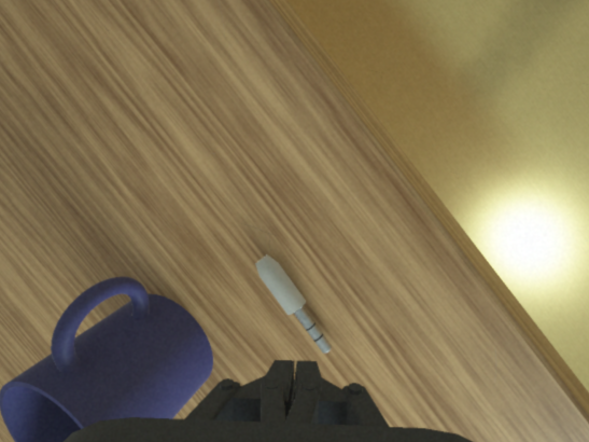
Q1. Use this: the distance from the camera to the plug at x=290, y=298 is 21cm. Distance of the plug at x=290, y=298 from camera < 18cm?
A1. No

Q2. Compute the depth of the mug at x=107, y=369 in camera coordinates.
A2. 21cm

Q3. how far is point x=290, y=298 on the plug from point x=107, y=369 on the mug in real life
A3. 11cm

